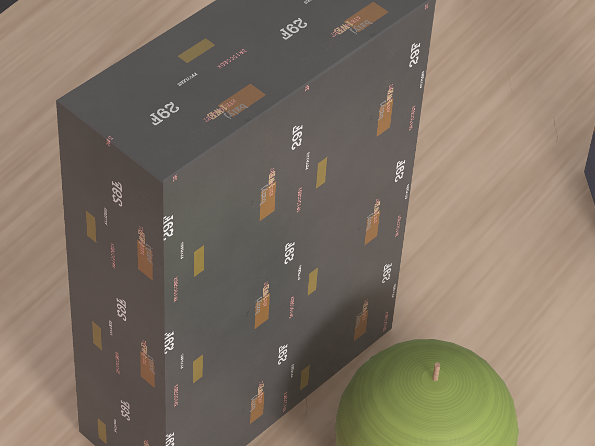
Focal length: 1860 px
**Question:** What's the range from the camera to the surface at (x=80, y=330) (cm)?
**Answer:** About 81 cm.

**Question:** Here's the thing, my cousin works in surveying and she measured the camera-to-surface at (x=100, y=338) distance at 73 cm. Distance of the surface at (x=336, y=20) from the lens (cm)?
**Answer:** About 68 cm.

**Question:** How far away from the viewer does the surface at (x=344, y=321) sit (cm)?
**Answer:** About 80 cm.

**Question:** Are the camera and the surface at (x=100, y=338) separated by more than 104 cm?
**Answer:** Nope.

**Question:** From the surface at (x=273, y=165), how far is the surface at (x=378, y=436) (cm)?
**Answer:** About 13 cm.

